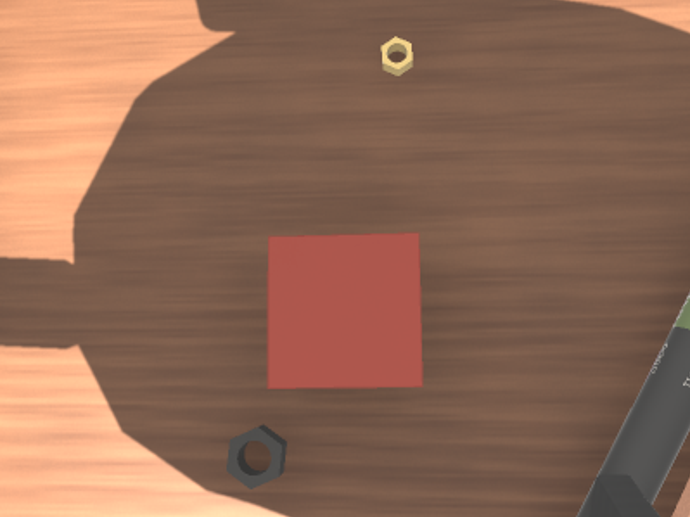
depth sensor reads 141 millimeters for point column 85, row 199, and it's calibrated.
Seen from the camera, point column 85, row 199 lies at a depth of 141 millimeters.
